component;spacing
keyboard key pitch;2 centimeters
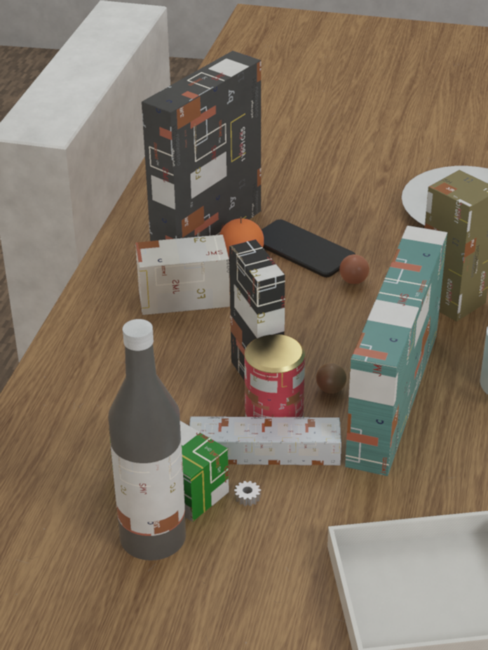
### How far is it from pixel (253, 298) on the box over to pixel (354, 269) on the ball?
30 centimeters

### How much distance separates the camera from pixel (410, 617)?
138 centimeters

